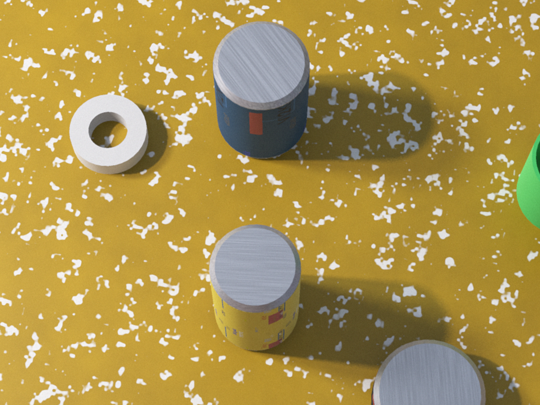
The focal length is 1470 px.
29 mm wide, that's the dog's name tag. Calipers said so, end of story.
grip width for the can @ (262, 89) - 71 mm
